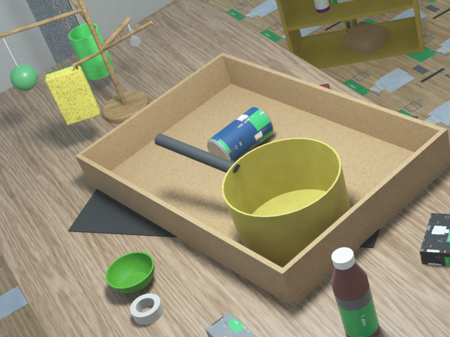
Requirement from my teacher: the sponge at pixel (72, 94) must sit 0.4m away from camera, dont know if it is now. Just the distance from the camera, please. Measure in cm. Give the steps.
True size ≈ 7.7 cm
Endpoints: (55, 101), (90, 86)
Size in pixels = √((90 − 55)² + (101 − 86)²) = 38 px
Focal length ≈ 850 px
Depth = focal length × true size ÷ size in pixels = 850 × 7.7 ÷ 38 = 172.2 cm
